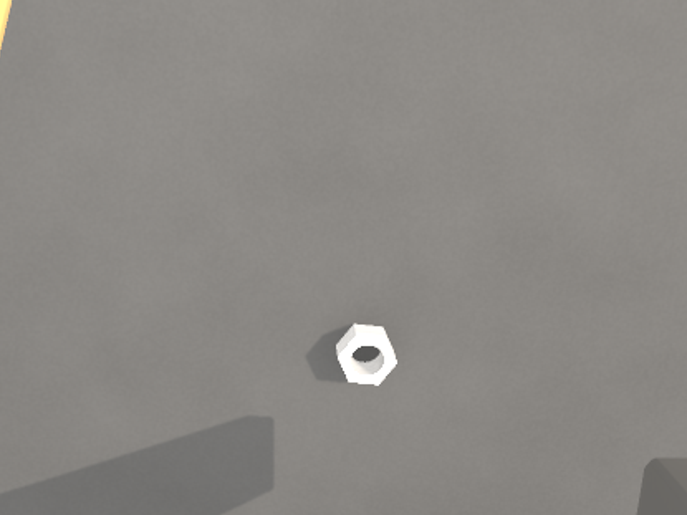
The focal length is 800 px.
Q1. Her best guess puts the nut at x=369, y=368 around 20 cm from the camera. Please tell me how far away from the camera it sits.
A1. 15 cm

